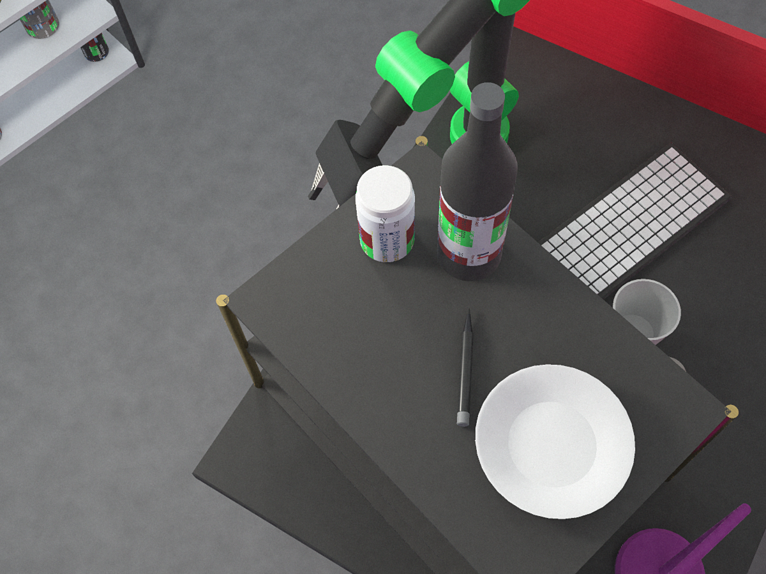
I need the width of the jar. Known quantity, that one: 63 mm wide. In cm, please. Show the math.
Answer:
Physical size ≈ 6.3 cm, as given
No estimate is needed, so the answer is 6.3 cm.
